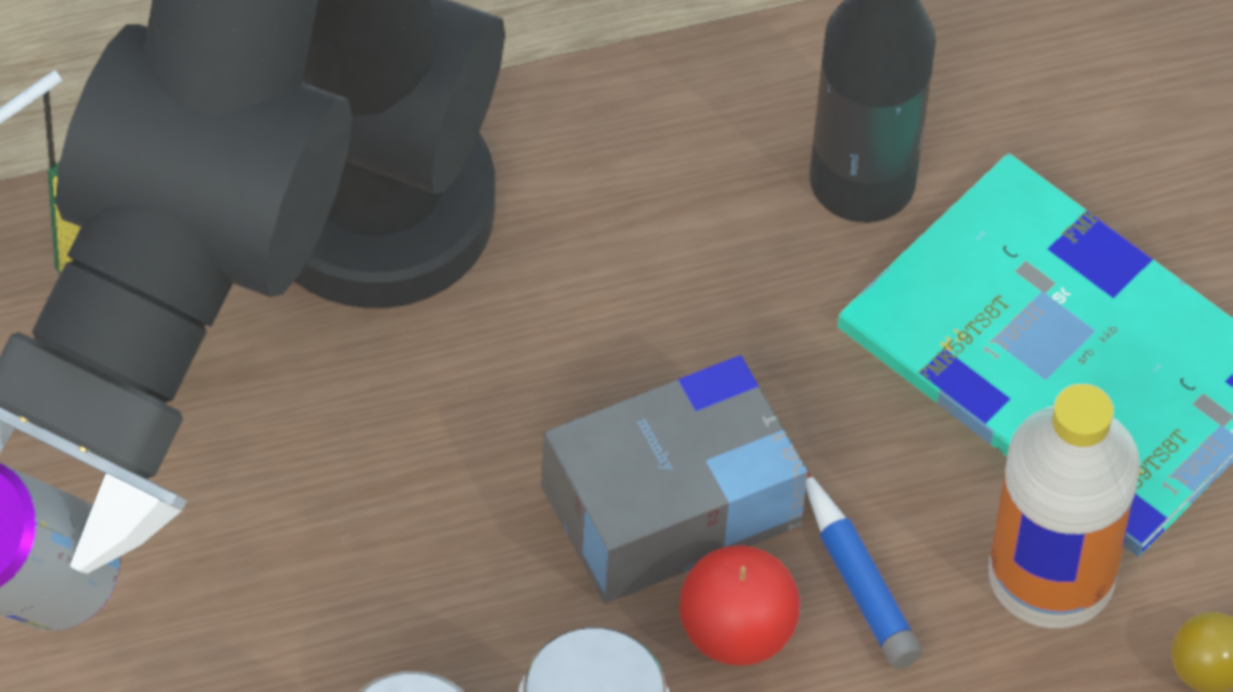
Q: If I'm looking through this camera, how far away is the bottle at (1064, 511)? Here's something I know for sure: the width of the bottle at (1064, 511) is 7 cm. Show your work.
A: True size = 7.0 cm (from the question)
Edge pixels: (1000, 492), (1128, 518)
Apparent size = √((1128 − 1000)² + (518 − 492)²) = 131 px
Focal length ≈ 5750 px
Distance = focal length × true size / apparent size = 5750 × 7.0 / 131 = 307.3 cm
